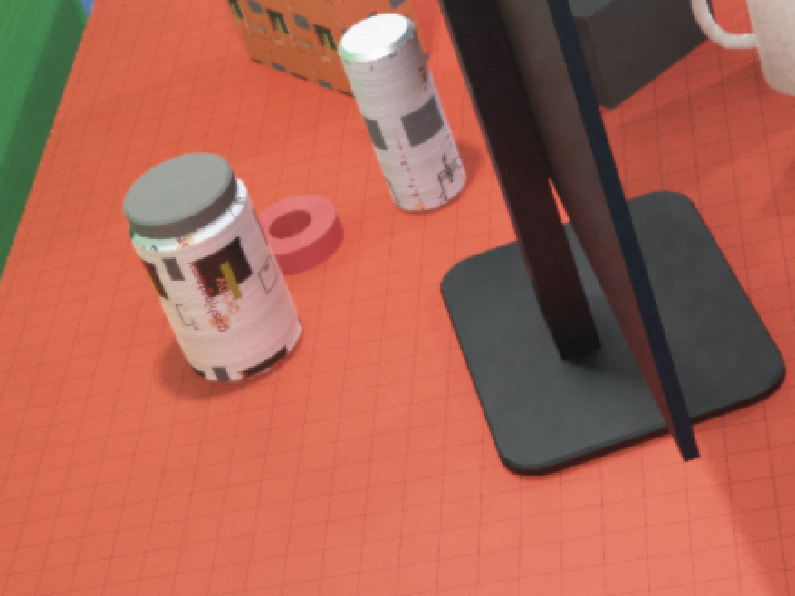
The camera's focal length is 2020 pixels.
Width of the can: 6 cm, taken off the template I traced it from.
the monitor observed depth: 124.7 cm
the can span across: 6 cm
